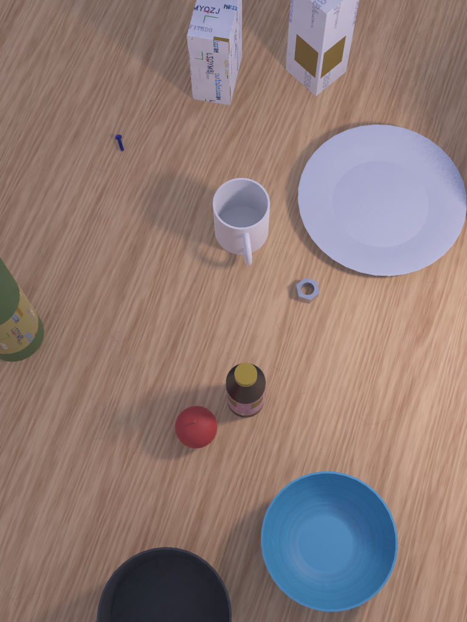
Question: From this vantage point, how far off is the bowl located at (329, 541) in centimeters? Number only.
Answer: 125

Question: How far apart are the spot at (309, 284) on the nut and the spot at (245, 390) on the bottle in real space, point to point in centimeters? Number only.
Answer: 24

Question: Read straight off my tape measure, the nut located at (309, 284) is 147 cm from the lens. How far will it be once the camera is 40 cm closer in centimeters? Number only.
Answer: 107

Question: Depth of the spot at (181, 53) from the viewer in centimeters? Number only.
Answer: 164

